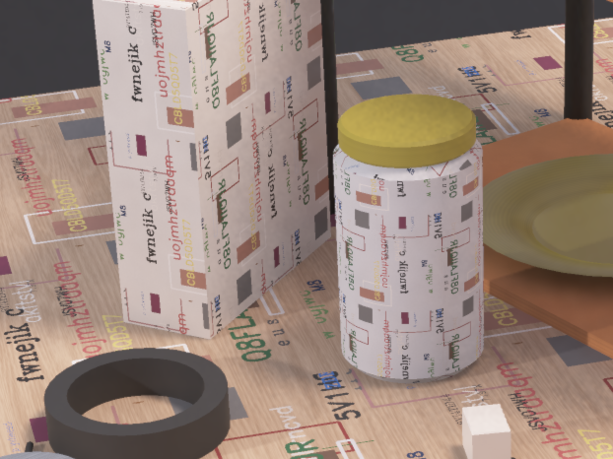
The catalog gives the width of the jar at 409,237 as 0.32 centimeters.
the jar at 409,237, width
0.32 centimeters can't be right. It looks like about 8 centimeters.

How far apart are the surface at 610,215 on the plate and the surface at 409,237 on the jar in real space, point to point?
roughly 25.1 centimeters

